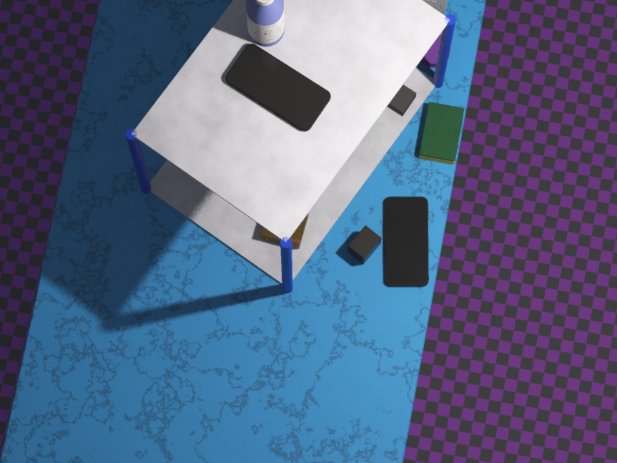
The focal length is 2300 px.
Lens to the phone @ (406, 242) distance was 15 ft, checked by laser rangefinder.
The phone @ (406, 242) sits 15 ft from the camera.
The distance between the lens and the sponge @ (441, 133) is 15 ft.
